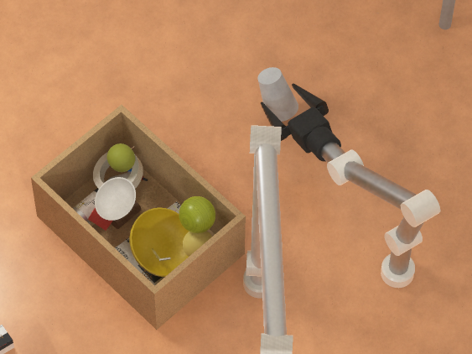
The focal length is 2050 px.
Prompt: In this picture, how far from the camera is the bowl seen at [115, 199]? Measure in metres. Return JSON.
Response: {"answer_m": 4.3}

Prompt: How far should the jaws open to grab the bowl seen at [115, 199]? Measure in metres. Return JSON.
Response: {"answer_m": 0.1}

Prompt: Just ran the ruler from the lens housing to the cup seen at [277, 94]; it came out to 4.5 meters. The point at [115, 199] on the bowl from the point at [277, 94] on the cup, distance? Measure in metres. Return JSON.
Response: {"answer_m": 0.4}

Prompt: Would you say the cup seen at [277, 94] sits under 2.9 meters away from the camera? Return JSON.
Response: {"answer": false}

